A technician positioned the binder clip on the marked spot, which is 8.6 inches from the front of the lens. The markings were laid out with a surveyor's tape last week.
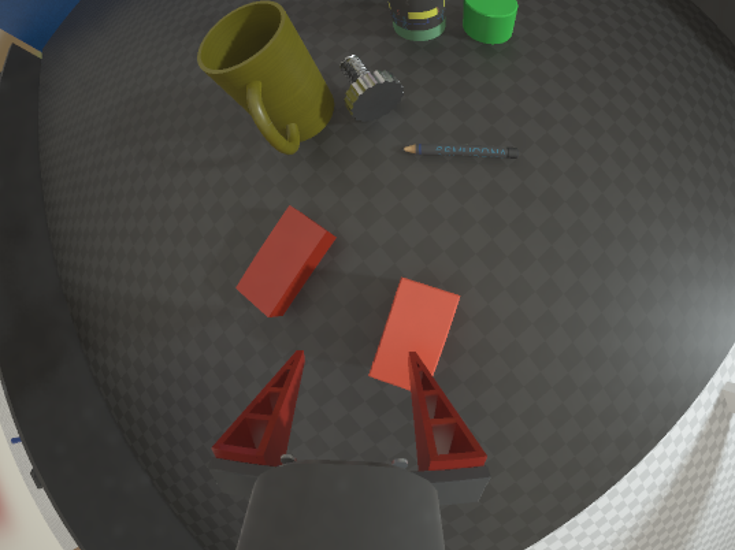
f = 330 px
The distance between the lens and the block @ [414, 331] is 7.5 inches.
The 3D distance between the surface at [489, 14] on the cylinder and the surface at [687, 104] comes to 9.6 inches.
